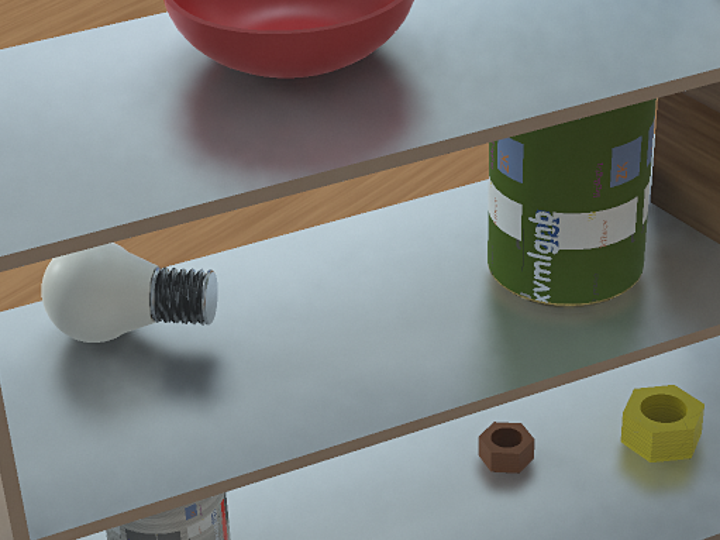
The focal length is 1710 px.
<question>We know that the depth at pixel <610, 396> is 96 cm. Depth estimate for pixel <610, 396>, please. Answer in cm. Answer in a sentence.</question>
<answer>The stated value is 96 cm.</answer>
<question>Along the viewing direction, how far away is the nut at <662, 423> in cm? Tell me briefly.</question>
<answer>90.7 cm.</answer>
